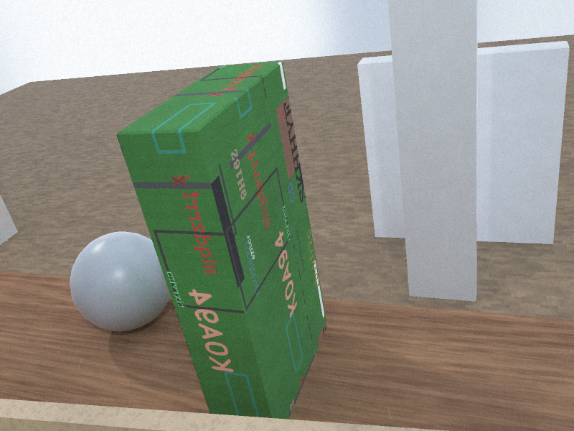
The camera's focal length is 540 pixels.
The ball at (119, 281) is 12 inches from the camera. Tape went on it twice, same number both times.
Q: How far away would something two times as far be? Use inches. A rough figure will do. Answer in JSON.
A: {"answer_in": 24}
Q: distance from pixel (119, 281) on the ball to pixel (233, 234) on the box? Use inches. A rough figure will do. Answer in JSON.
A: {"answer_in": 5}
